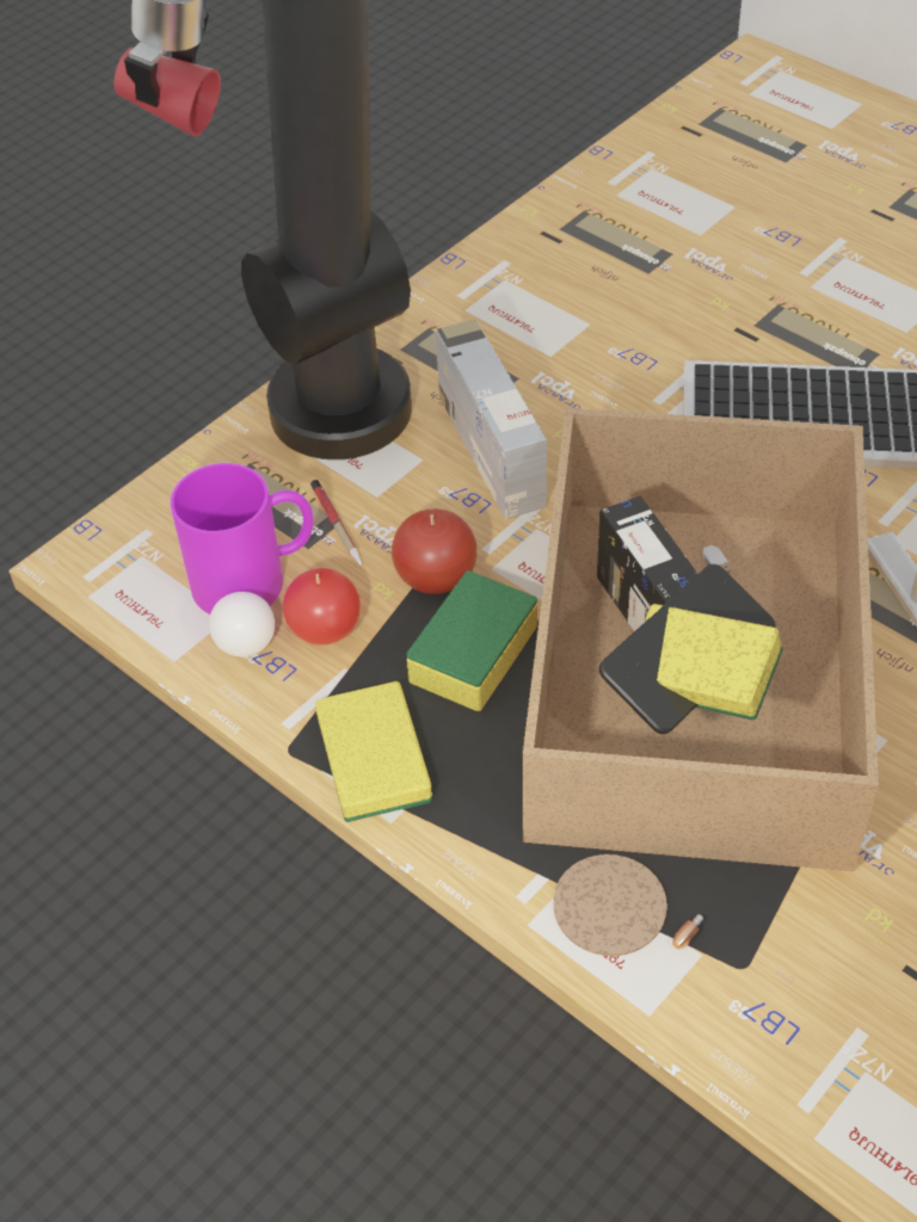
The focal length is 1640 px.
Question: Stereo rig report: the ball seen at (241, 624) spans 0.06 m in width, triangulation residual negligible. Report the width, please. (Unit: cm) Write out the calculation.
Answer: Real size: about 6.0 cm (given)
Answer: 6.0 cm
